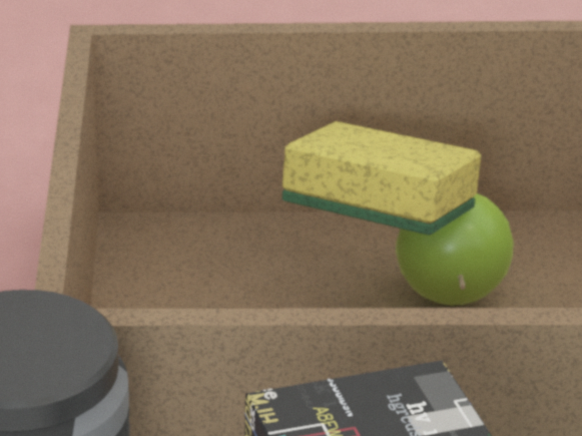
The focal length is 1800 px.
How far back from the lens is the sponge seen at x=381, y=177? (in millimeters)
918 millimetres.

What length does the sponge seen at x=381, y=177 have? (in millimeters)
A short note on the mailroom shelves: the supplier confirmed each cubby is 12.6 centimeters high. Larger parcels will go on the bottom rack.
101 millimetres.

